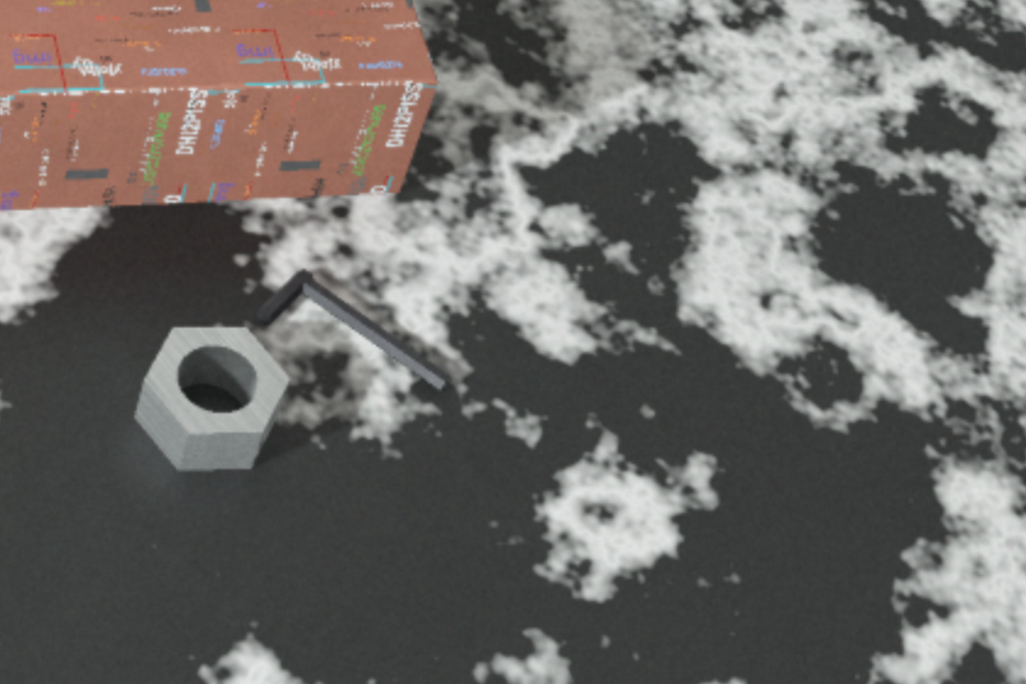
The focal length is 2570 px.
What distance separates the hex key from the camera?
Depth: 678 mm.
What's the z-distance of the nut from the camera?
Roughly 654 mm.
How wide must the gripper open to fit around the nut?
That'd be about 33 mm.
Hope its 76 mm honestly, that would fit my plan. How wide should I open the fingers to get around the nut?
My estimate is 33 mm.
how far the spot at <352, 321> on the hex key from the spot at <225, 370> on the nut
Looks like 42 mm.
